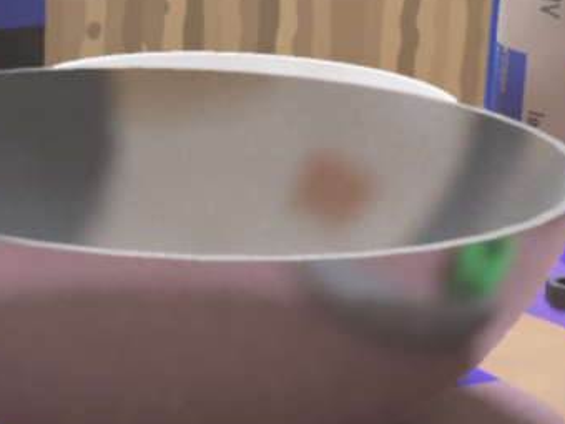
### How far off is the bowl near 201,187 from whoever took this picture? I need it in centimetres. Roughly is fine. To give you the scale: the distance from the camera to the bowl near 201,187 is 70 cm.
You said it's 70 cm.

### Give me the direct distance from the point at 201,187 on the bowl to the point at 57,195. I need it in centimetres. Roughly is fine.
It comes to 5 cm.

